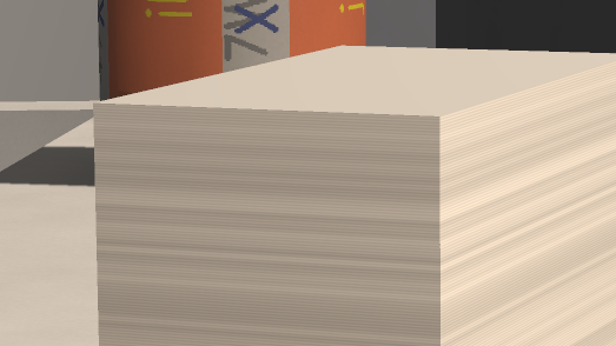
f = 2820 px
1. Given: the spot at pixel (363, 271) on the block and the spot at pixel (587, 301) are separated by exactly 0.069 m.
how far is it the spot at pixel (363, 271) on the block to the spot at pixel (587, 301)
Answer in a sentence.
A straight line from the spot at pixel (363, 271) on the block to the spot at pixel (587, 301) would be 0.069 m long.
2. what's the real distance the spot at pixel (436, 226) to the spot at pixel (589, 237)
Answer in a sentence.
A straight line from the spot at pixel (436, 226) to the spot at pixel (589, 237) would be 0.068 m long.
